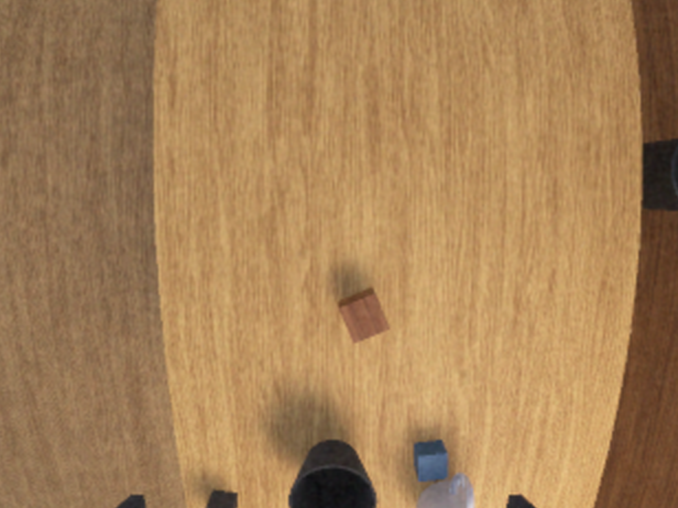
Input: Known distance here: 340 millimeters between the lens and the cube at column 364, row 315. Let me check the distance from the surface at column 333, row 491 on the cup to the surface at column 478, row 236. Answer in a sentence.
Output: I get 241 millimeters.
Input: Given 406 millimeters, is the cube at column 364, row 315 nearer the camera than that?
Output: yes
